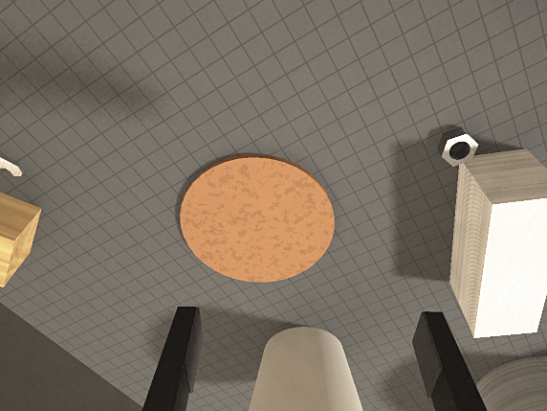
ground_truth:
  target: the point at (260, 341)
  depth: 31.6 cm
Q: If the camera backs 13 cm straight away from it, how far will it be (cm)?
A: 44.6 cm
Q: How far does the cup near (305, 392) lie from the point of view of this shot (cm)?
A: 25.3 cm
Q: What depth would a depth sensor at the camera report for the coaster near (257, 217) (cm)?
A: 24.8 cm
